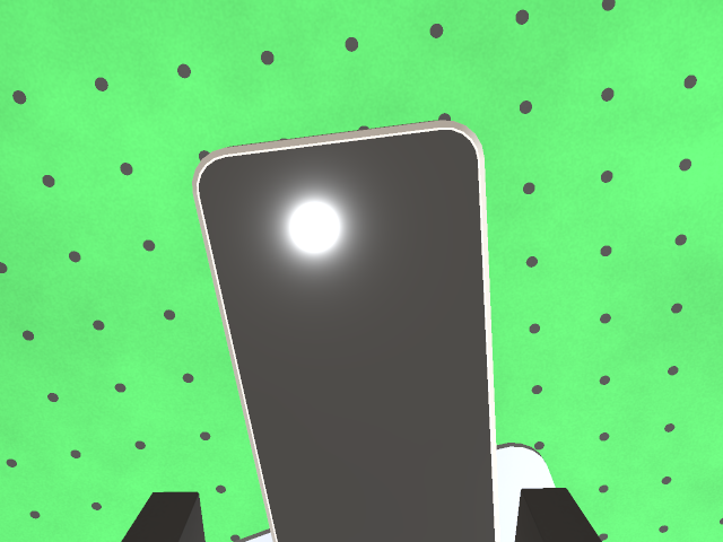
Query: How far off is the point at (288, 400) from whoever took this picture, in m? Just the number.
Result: 0.13
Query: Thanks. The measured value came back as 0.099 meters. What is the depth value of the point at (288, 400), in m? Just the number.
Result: 0.099
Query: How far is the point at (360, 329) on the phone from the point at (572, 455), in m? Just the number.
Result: 0.062
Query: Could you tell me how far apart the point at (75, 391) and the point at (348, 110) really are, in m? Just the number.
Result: 0.084
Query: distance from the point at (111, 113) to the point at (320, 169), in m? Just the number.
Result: 0.04
